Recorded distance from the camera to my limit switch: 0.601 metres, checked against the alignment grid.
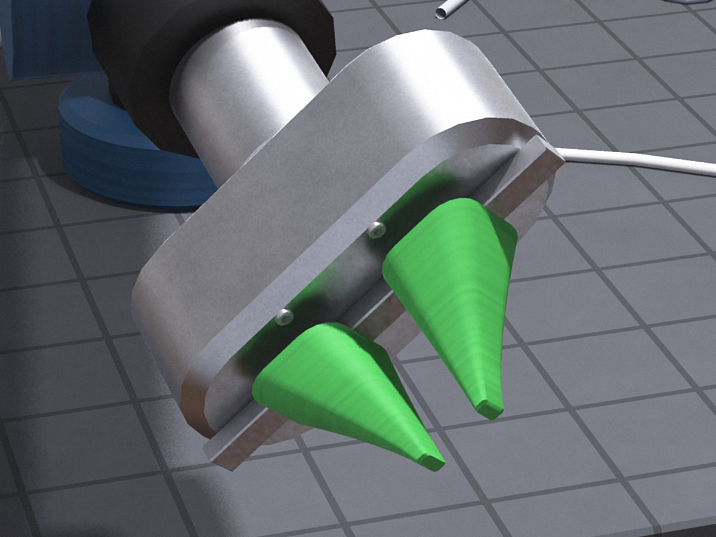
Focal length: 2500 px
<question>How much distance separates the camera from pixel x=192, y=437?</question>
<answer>Maybe 0.936 metres.</answer>
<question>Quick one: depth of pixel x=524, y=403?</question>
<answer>I'd say 0.959 metres.</answer>
